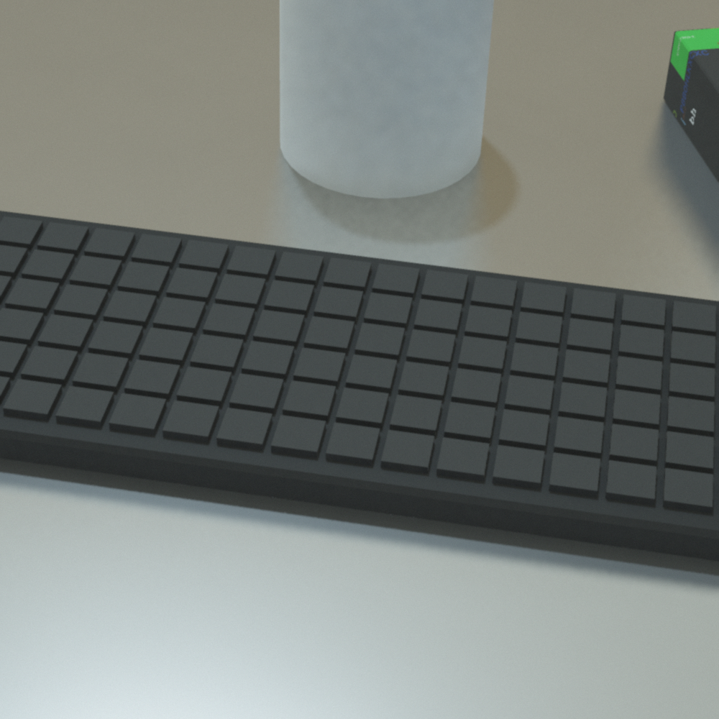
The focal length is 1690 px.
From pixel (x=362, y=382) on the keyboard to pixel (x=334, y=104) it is 15 centimeters.
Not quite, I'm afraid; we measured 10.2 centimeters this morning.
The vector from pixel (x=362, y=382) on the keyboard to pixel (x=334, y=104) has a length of 10.2 centimeters.
